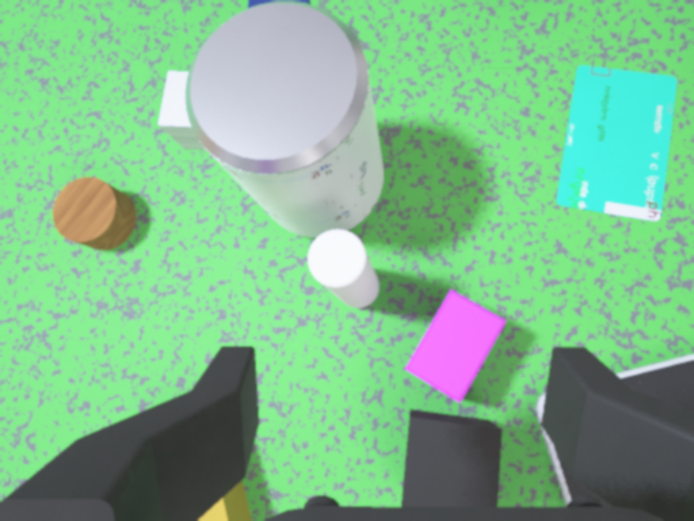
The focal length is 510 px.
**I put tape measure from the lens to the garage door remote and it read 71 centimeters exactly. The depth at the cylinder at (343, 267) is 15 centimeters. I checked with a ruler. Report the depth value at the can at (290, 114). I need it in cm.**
14 centimeters.

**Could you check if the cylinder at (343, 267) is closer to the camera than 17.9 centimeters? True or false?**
True.

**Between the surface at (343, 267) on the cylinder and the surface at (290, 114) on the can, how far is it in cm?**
4.6 centimeters.

